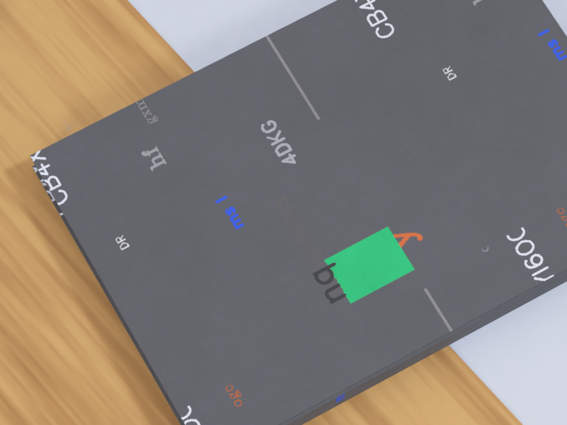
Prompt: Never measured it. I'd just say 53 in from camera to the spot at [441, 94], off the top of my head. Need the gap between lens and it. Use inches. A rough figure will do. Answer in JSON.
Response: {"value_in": 33}

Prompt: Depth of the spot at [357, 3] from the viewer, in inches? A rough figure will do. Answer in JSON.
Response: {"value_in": 33}

